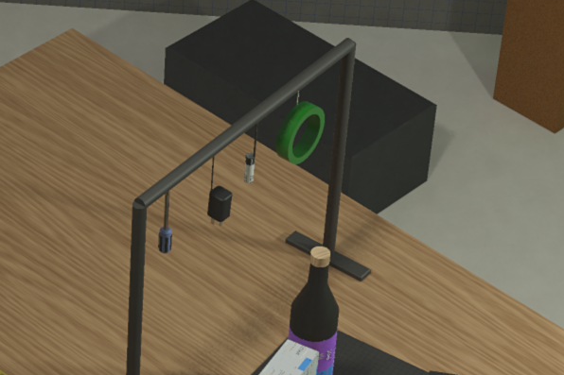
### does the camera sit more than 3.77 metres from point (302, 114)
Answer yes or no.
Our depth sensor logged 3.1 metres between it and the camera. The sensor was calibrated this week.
no

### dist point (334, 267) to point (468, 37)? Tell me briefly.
Straight line: 1.79 metres.

